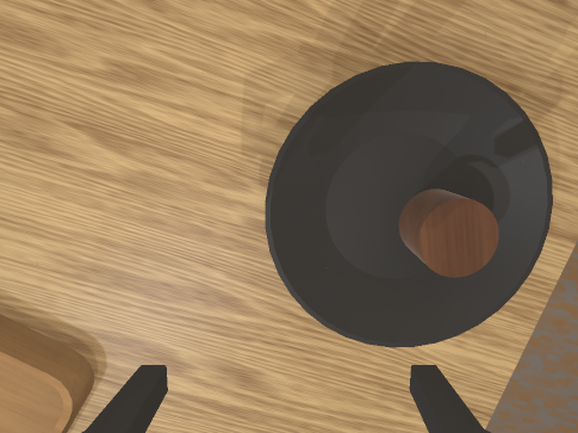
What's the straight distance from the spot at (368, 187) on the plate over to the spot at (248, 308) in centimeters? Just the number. 10.6
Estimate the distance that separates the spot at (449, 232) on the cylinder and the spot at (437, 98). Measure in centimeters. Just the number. 7.2
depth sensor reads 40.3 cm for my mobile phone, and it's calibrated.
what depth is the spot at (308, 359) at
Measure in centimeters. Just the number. 24.1
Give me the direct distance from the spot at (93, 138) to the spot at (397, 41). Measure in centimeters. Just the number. 17.9
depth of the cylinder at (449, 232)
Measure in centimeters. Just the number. 18.2
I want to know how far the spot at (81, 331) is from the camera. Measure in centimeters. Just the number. 23.6
